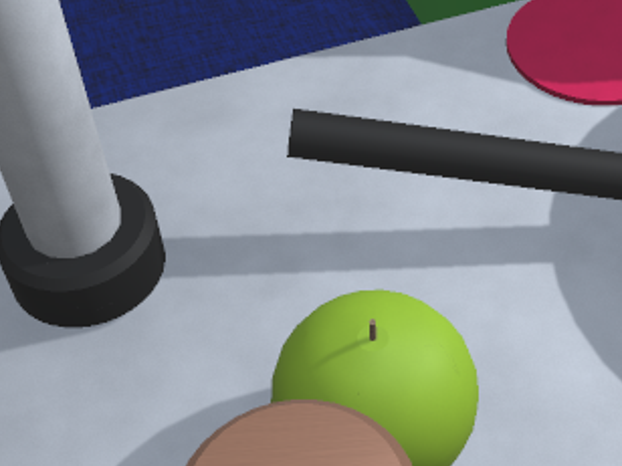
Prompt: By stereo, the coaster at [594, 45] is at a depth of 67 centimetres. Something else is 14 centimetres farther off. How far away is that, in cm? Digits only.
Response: 81

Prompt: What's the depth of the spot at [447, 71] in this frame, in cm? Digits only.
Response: 67

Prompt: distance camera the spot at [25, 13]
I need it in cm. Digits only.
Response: 43

